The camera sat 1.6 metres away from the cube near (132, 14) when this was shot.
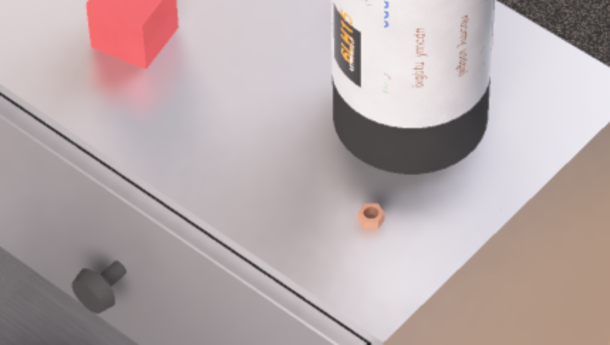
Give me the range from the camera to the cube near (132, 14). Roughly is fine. 1.6 metres.
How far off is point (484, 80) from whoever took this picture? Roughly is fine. ~1.5 metres.
